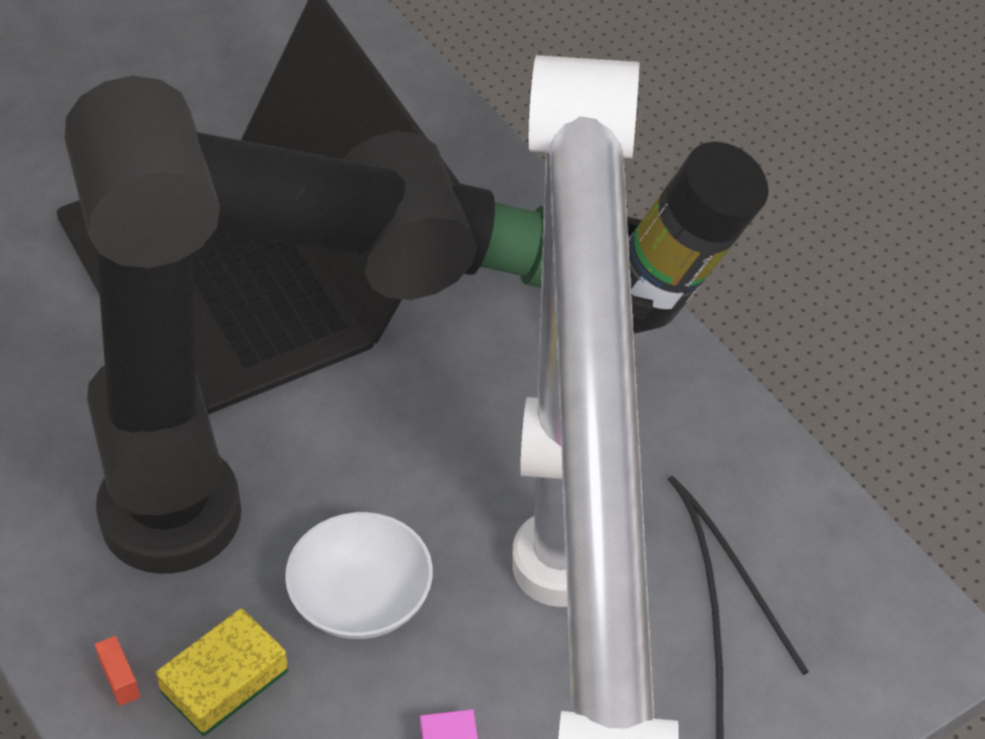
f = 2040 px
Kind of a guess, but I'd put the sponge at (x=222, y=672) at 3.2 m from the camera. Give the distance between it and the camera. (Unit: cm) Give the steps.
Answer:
Actual size ≈ 6.9 cm
Edge pixels: (198, 639), (247, 702)
Size in pixels = √((247 − 198)² + (702 − 639)²) = 80 px
Distance = focal length × actual size / size in pixels = 2040 × 6.9 / 80 = 175.9 cm
